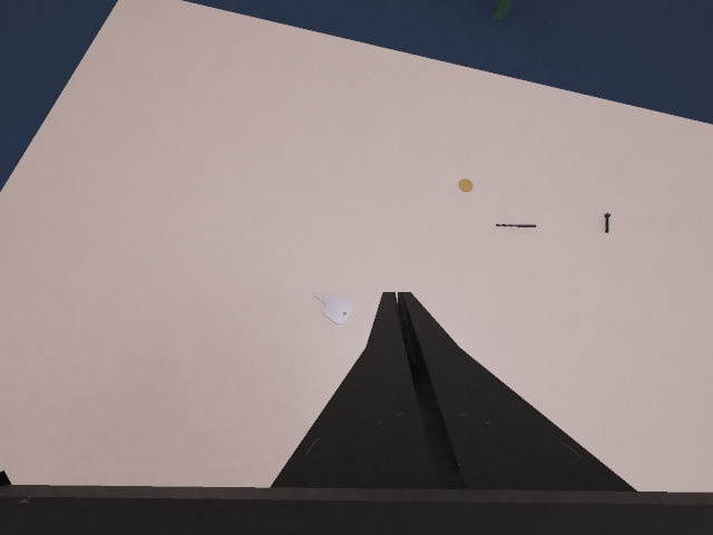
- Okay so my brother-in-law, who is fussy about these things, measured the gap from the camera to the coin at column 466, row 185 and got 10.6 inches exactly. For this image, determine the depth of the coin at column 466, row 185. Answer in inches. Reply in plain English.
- The camera depth at the coin at column 466, row 185 is 10.6 inches.
